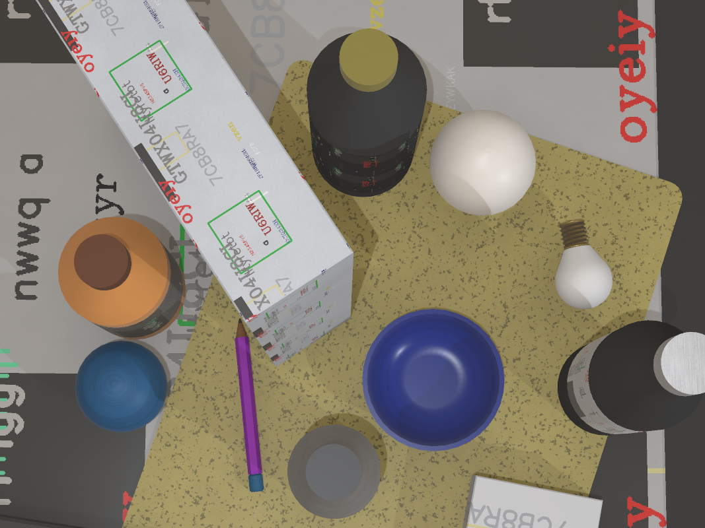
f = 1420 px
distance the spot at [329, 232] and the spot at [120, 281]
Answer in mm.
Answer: 200 mm
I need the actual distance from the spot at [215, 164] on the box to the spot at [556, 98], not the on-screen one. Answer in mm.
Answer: 368 mm
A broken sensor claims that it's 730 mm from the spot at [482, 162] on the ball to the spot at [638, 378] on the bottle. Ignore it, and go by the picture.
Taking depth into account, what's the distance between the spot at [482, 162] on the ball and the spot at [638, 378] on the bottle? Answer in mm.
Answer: 191 mm
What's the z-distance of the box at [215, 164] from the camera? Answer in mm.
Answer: 631 mm
